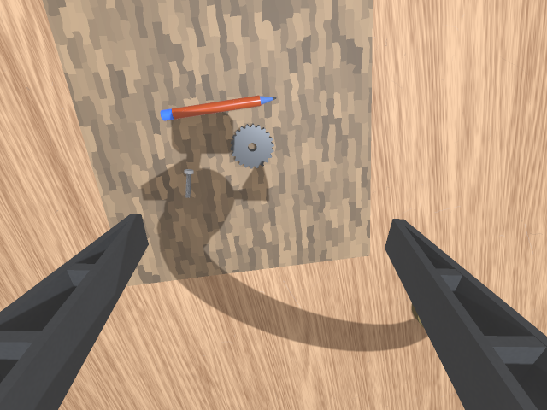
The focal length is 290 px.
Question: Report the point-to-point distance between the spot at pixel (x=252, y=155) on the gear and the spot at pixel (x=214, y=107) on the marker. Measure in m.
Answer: 0.069 metres

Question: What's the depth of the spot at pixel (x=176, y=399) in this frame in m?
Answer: 0.488 metres

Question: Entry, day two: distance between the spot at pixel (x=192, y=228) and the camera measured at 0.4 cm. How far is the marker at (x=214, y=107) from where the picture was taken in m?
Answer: 0.338 metres

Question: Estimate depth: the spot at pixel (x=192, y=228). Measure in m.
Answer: I think there's been a mix-up: it looks like 0.395 metres, not 0.4 cm.

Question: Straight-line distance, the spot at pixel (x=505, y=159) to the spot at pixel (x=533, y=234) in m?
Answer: 0.137 metres

